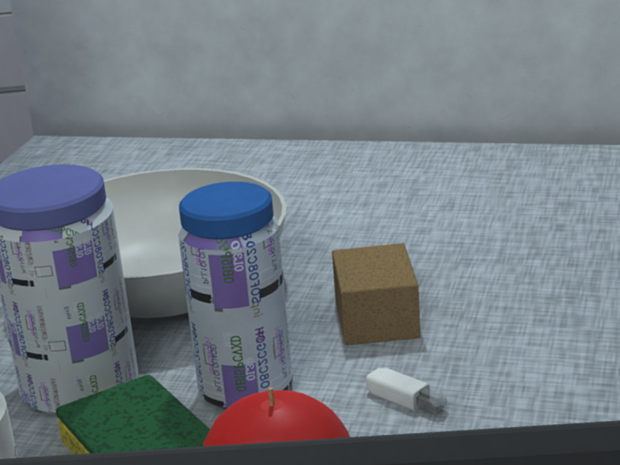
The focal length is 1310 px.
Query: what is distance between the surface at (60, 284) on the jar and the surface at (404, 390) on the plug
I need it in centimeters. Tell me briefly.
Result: About 22.2cm.
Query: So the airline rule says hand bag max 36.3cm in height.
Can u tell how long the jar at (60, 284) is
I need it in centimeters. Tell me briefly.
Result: 15cm end to end.
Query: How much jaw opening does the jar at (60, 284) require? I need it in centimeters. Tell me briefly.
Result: Probably around 7.8cm.
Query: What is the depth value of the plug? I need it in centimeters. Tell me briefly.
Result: It's about 80.8cm away.
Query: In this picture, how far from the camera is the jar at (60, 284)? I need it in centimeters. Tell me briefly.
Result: Approximately 79.7cm.
